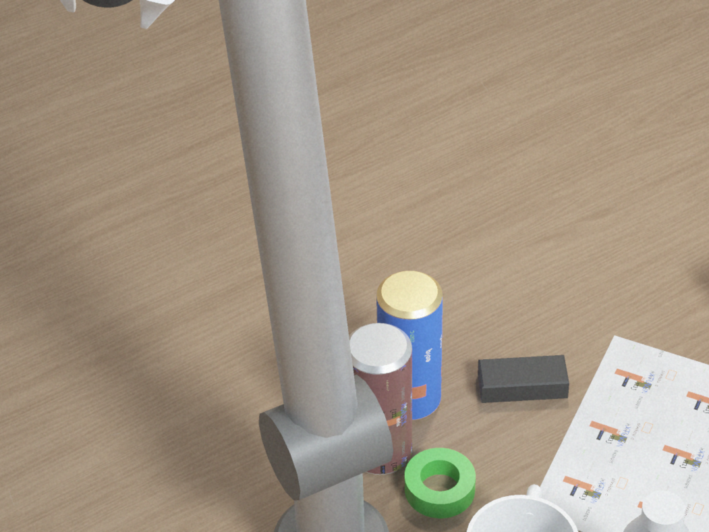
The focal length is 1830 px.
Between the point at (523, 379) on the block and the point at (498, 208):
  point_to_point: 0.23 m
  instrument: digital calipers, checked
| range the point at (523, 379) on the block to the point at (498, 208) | 0.23 m |
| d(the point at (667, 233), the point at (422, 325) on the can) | 0.34 m |
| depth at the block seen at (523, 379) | 1.53 m |
